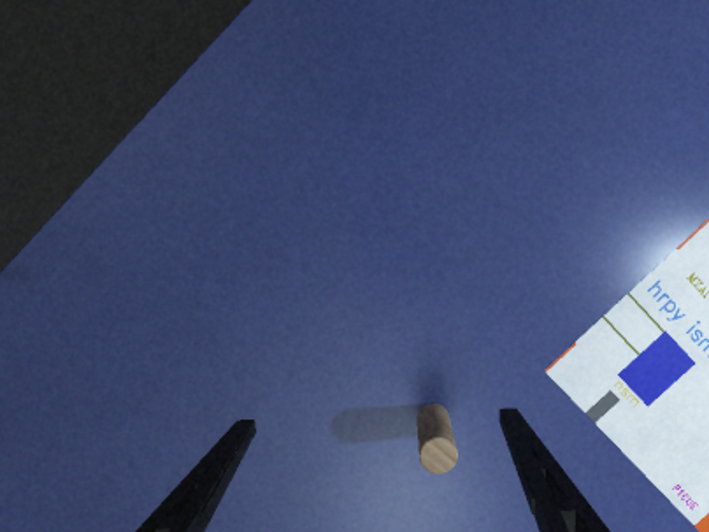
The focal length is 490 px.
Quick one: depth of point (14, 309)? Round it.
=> around 0.33 metres
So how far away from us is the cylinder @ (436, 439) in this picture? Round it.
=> around 0.26 metres
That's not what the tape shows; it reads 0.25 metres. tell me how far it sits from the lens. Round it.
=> 0.25 metres
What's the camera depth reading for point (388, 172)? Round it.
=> around 0.29 metres
